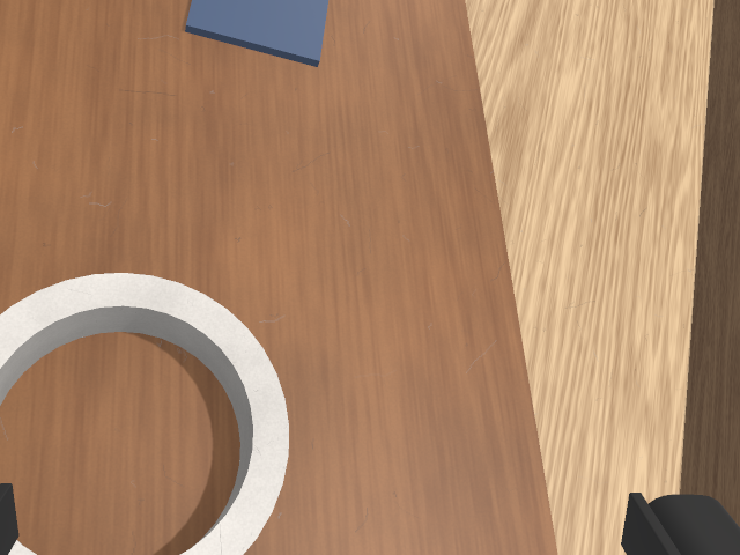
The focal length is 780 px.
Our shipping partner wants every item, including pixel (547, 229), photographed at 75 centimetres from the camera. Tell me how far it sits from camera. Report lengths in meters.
Relative to the camera, pixel (547, 229) sits at a depth of 0.329 metres.
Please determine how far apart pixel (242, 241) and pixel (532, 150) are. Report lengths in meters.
From pixel (242, 241) to pixel (532, 150) it is 0.138 metres.
